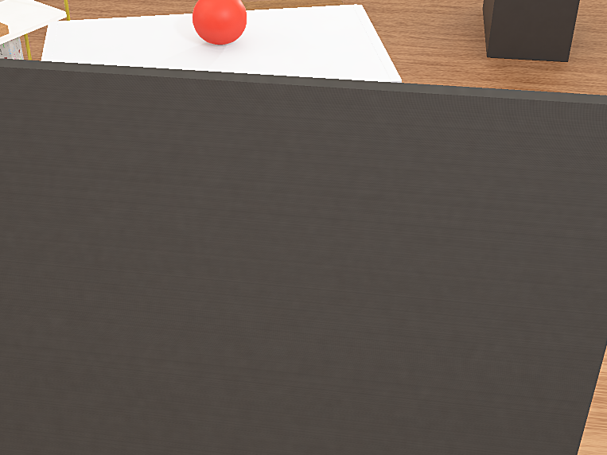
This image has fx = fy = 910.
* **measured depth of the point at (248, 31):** 142.7 cm
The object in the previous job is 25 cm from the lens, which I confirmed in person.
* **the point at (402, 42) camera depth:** 419.1 cm
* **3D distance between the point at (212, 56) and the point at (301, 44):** 14 cm
